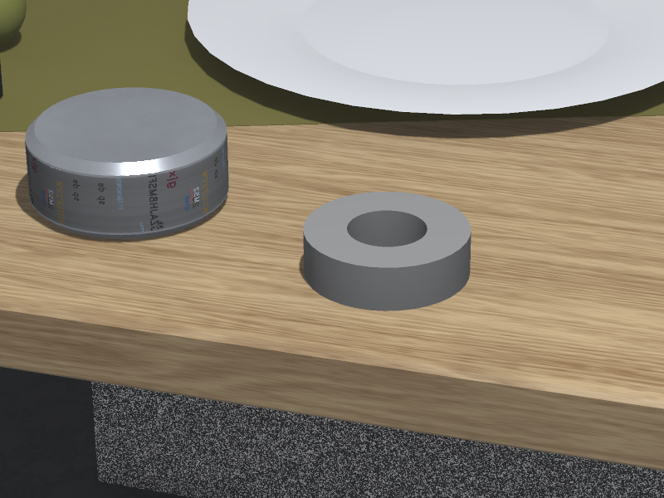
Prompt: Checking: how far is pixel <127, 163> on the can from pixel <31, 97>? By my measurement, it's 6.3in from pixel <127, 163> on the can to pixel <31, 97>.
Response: 6.3in

